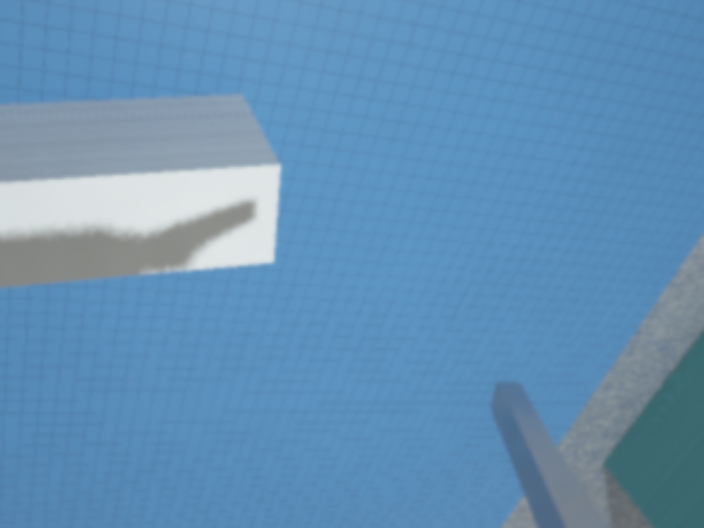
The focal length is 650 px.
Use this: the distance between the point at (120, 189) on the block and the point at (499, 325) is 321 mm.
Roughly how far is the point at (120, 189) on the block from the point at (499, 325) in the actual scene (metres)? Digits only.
0.321
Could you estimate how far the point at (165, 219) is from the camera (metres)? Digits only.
0.257
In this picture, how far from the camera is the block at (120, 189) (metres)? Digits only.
0.242
